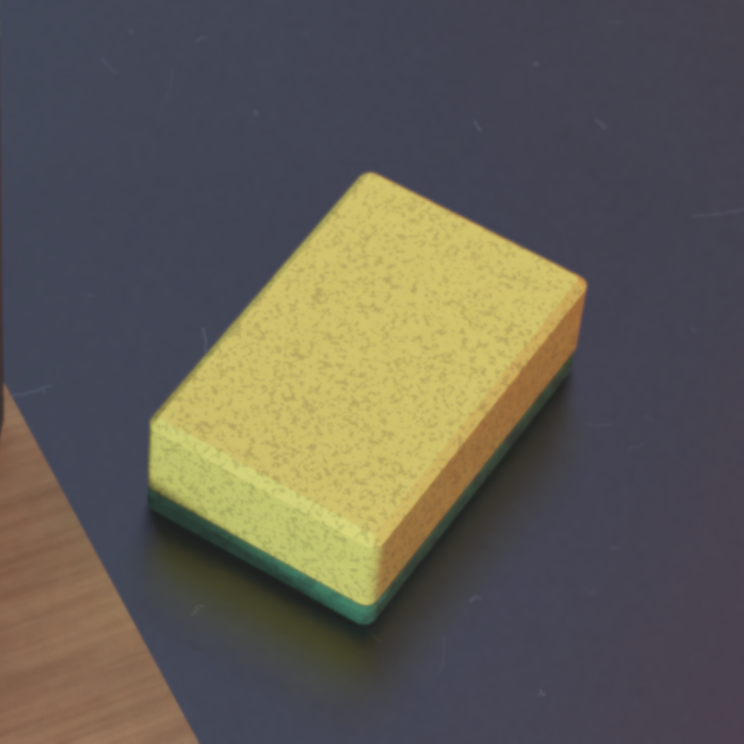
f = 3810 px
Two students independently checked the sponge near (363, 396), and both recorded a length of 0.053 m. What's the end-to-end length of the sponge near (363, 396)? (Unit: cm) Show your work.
True span ~ 5.3 cm (given)
So the length is 5.3 cm.
